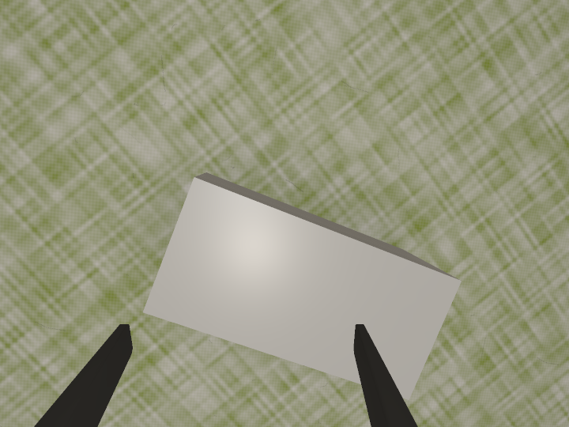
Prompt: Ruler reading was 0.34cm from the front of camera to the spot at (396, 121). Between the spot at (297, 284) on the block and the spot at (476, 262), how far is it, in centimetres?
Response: About 10.5cm

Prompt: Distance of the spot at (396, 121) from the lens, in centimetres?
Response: About 18cm, going by the photo. Is 0.34cm a typo?

